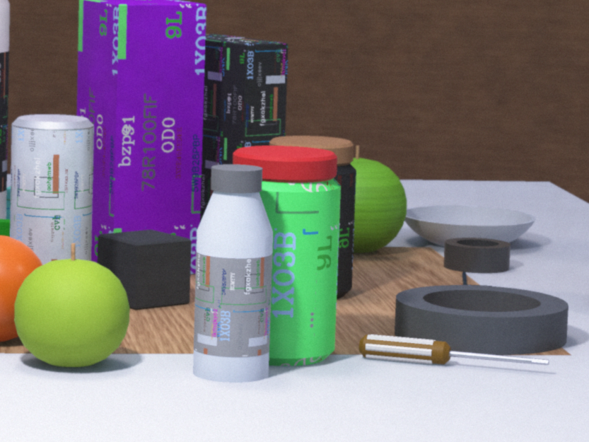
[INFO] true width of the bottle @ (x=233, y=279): 4 centimeters
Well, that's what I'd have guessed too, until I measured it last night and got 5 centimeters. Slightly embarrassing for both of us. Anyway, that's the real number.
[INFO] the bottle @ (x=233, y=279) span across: 5 centimeters
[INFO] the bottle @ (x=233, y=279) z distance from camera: 155 centimeters
